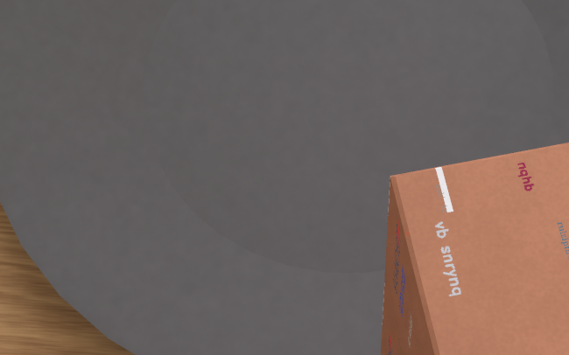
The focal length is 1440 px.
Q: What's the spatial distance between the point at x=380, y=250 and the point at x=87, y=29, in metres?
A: ~0.118 metres
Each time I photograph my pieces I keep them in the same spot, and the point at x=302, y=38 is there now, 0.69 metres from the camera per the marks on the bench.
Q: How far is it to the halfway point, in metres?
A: 0.345 metres
